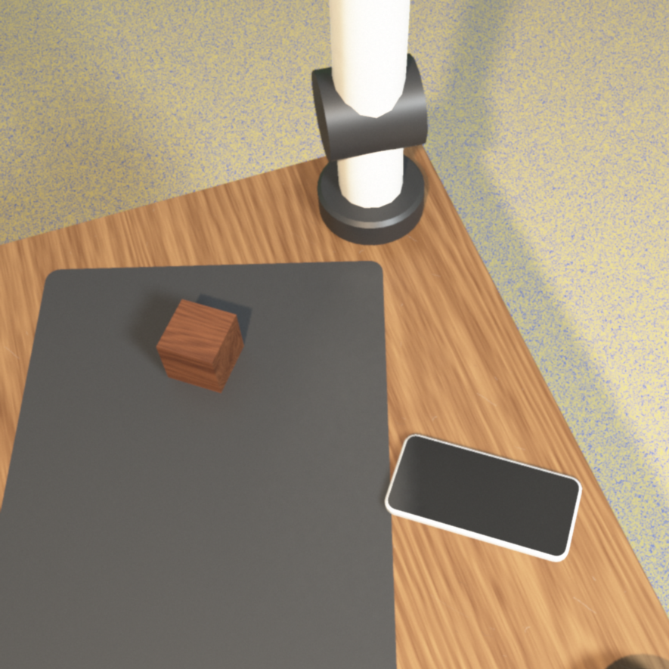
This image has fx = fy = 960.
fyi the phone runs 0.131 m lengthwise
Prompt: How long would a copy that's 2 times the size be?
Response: 0.262 m.

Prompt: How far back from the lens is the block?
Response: 0.705 m.

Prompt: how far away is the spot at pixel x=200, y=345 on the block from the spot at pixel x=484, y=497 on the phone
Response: 0.234 m.

